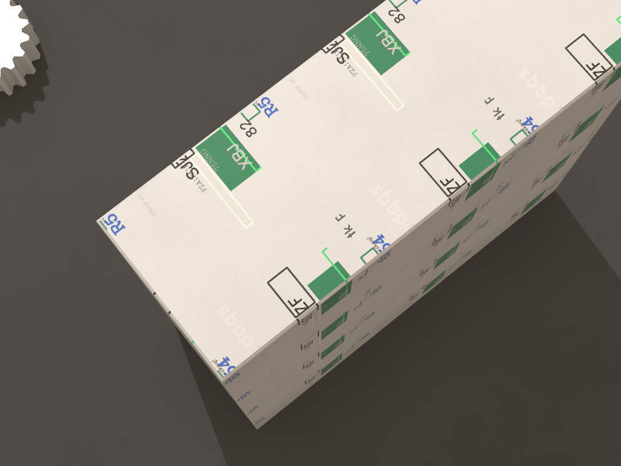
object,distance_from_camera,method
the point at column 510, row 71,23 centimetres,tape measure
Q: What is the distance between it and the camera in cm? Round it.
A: Based on your figure, 23 centimetres.
